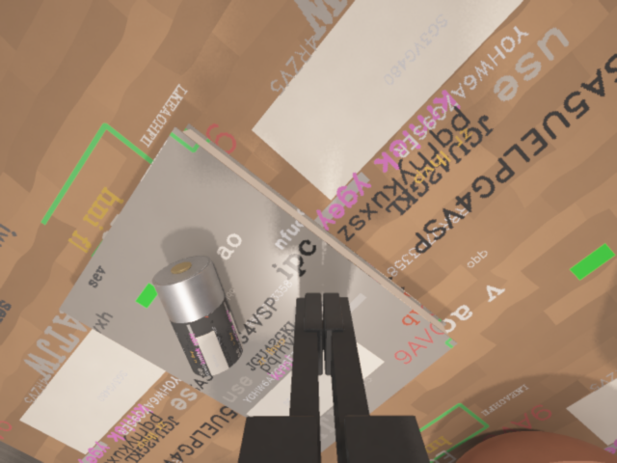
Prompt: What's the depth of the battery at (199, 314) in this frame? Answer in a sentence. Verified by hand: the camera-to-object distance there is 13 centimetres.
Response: The camera is 13 centimetres from the battery at (199, 314).

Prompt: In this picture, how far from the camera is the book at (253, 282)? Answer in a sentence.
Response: That's 14.9 centimetres.

